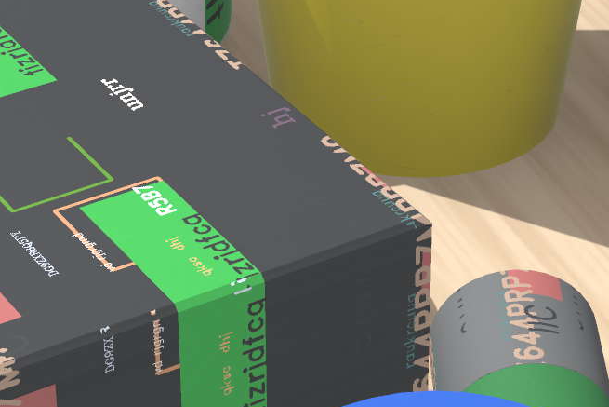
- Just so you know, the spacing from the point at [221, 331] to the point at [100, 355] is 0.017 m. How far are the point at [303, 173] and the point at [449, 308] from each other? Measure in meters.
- 0.097 m.
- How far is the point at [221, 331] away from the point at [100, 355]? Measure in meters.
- 0.017 m.
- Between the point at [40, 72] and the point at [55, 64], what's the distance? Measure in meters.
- 0.003 m.
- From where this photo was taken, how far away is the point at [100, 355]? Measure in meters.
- 0.312 m.
